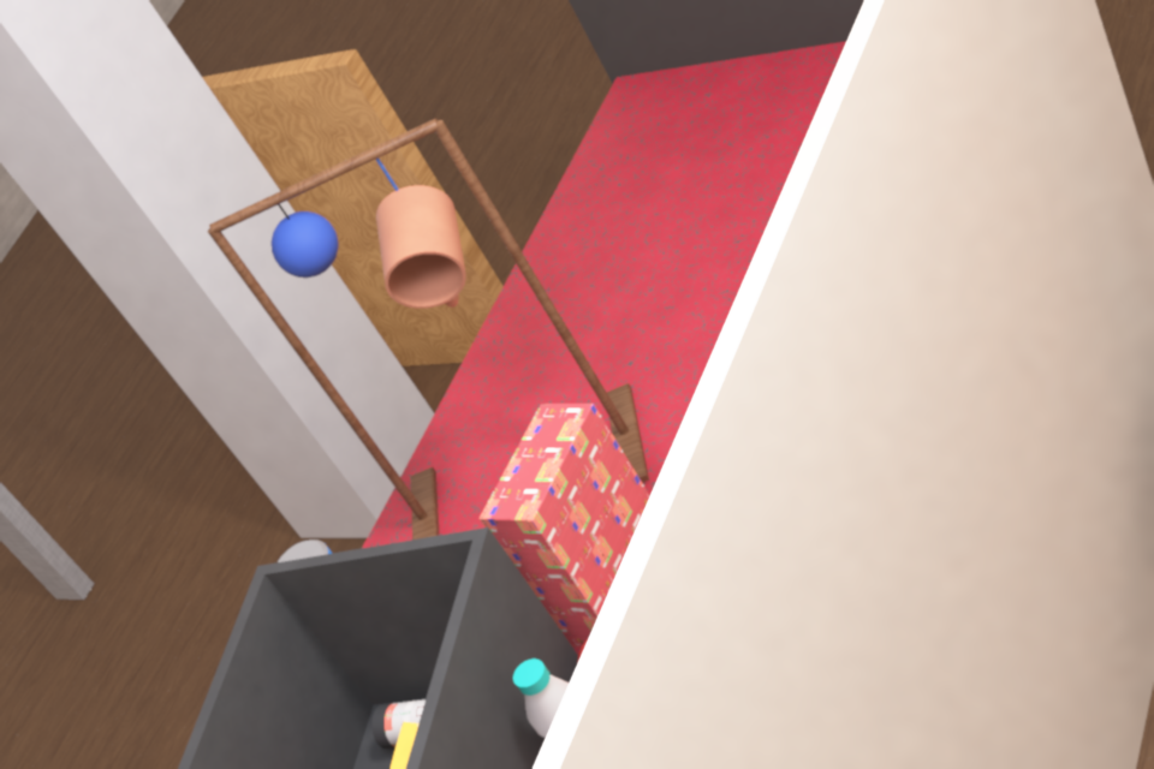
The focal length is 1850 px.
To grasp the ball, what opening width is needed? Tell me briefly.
Just about 0.06 metres.
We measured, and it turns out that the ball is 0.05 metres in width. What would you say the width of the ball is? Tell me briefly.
The stated value is 0.05 metres.
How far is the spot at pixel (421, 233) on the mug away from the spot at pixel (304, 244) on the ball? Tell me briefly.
0.1 metres
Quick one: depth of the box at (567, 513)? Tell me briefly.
The camera is 1.38 metres from the box at (567, 513).
